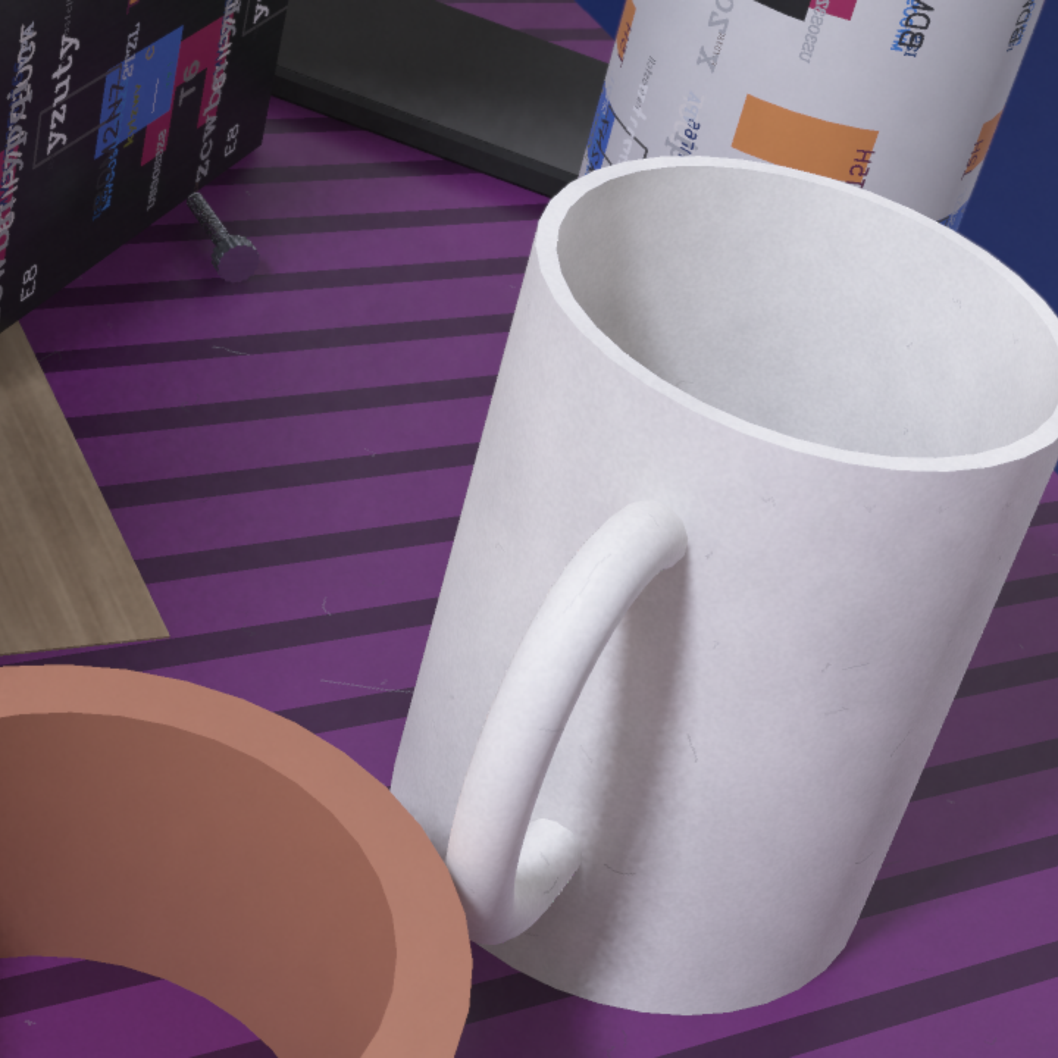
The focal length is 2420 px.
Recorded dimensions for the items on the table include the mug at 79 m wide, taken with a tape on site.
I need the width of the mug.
That 79 m doesn't fit this picture. I'd estimate 79 mm.

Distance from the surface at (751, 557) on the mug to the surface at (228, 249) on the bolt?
221 mm.

